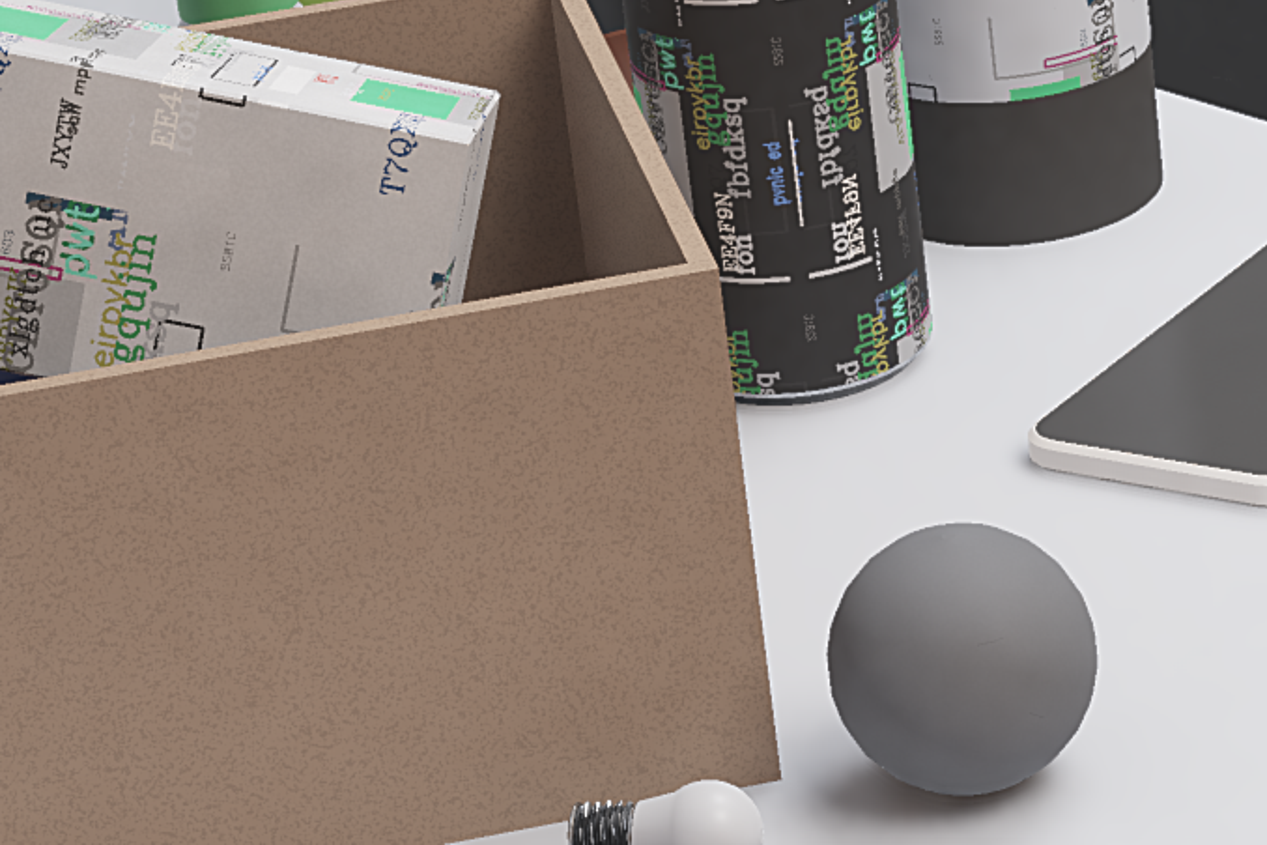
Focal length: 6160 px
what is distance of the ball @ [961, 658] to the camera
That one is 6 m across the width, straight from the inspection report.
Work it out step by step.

6 m can't be right, so I'll go by the picture.
Physical size ≈ 5.7 cm
Endpoints: (826, 658), (1097, 658)
Size in the image = 1097 - 826 = 271 px
Distance from the camera = focal length × physical size / size in the image = 6160 × 5.7 / 271 = 129.6 cm
